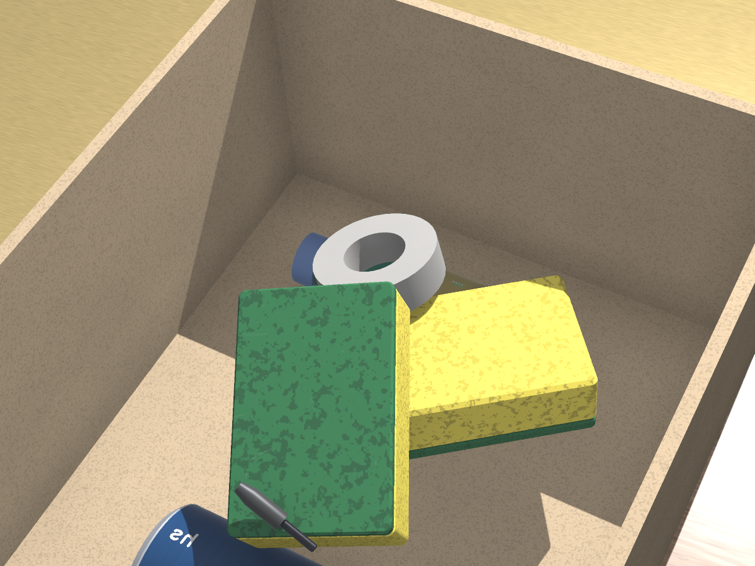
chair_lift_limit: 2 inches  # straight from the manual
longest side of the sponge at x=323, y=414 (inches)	4.6
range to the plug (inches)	22.5
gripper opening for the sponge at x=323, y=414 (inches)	3.1
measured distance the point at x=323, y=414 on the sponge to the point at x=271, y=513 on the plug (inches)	1.9
